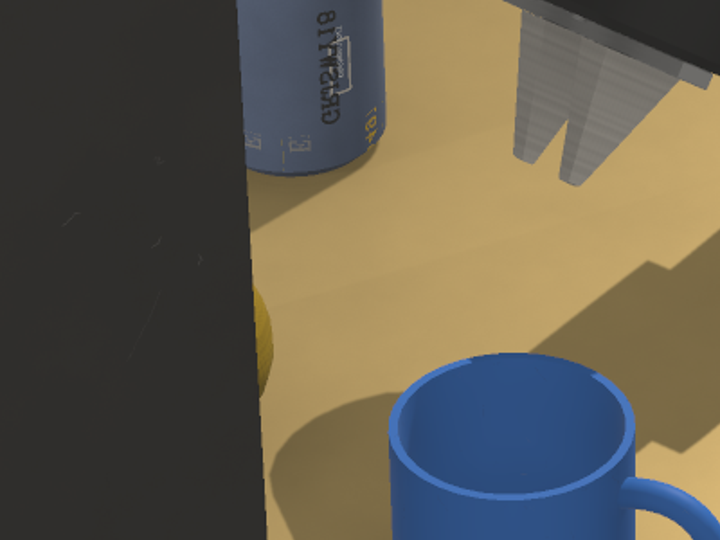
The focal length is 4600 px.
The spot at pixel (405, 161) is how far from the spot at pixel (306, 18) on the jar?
around 8.1 centimetres

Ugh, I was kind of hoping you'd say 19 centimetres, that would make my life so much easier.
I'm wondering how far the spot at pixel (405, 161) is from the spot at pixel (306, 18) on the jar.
around 8.1 centimetres

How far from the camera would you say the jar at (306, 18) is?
around 167.2 centimetres

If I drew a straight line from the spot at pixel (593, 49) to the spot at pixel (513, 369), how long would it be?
around 11.1 centimetres

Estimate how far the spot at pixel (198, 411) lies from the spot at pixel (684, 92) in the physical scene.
around 56.5 centimetres

